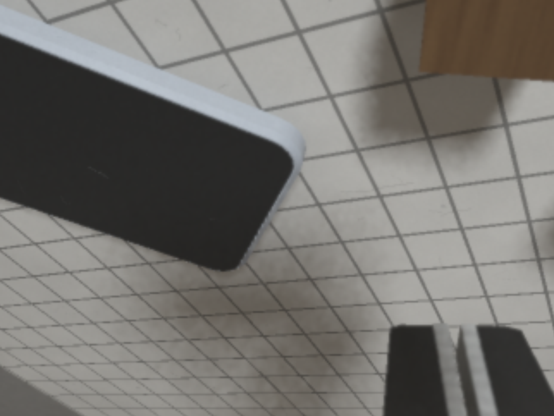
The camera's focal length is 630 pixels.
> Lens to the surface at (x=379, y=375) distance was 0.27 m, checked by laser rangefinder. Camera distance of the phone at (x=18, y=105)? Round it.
Depth: 0.17 m.
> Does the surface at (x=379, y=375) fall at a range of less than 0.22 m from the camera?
No.
